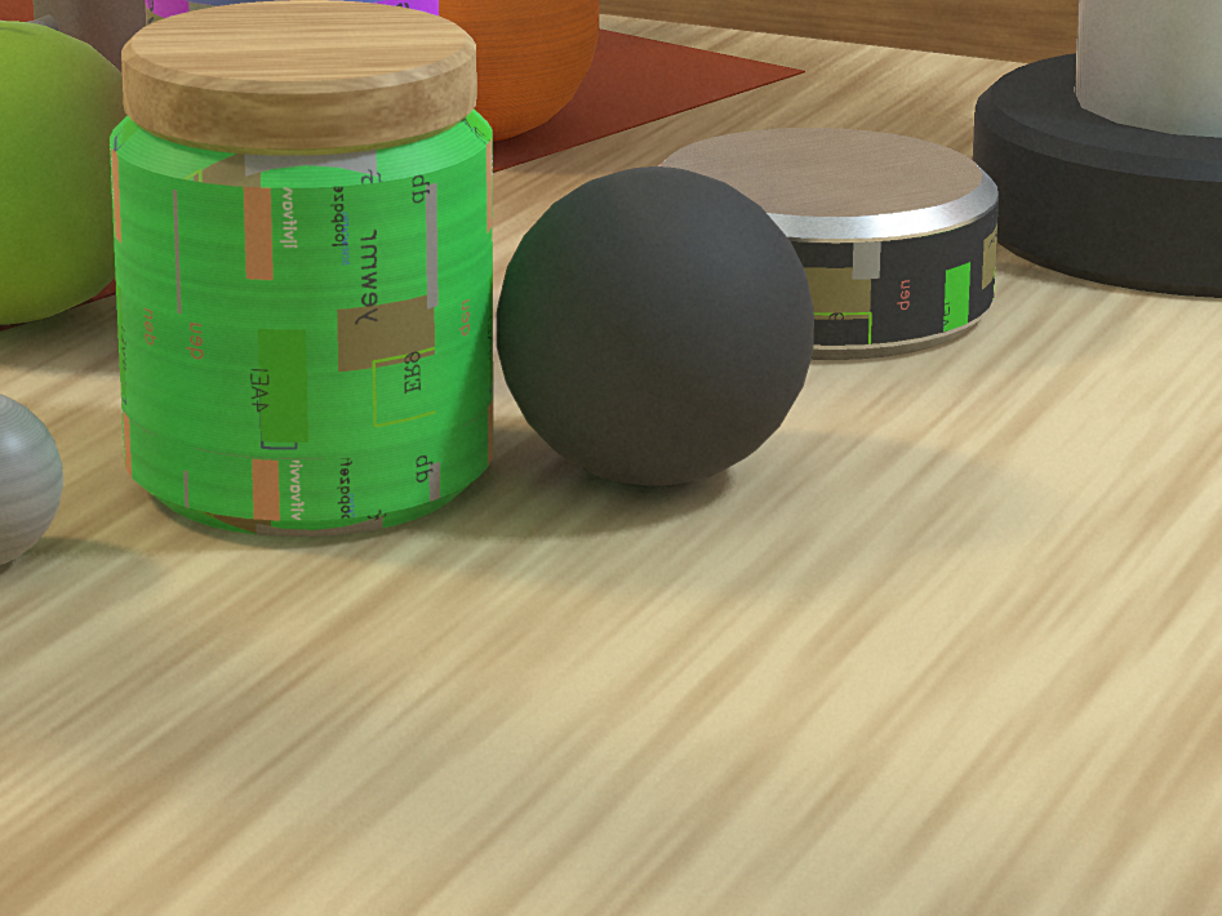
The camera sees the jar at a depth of 65 cm.
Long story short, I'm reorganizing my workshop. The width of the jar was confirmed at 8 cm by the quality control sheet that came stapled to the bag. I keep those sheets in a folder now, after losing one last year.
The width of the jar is 8 cm.
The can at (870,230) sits 80 cm from the camera.
